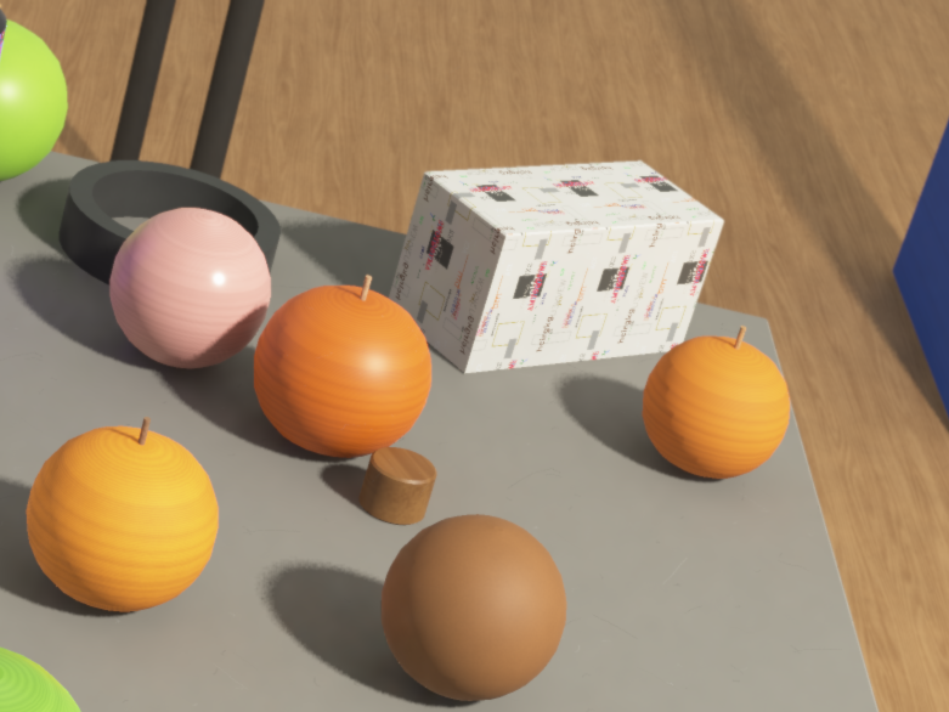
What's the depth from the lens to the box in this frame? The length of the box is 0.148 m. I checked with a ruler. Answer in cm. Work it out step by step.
Physical span = 14.8 cm (as stated)
Edges: (395, 275), (709, 259)
Span in the image = √((709 − 395)² + (275 − 259)²) = 314 px
Focal length ≈ 2880 px
Depth = focal length × physical span / span in the image = 2880 × 14.8 / 314 = 135.7 cm
